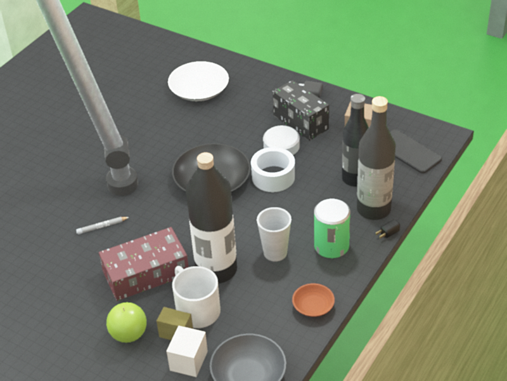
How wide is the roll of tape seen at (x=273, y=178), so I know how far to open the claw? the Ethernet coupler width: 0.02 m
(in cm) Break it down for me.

Distance from the camera ≈ 223.1 cm
Endpoints: (251, 169), (294, 169)
Span in the image = 294 - 251 = 43 px
Focal length ≈ 990 px
True span = distance from the camera × span in the image / focal length = 223.1 × 43 / 990 = 9.7 cm
